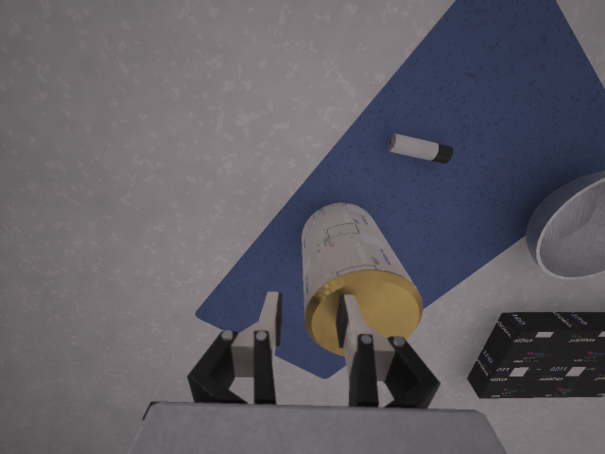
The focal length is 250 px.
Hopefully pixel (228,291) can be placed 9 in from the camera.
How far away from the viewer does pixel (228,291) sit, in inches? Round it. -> Pixel (228,291) sits 11 in from the camera.
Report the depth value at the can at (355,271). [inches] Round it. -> Seen from the camera, the can at (355,271) lies at a depth of 5 in.
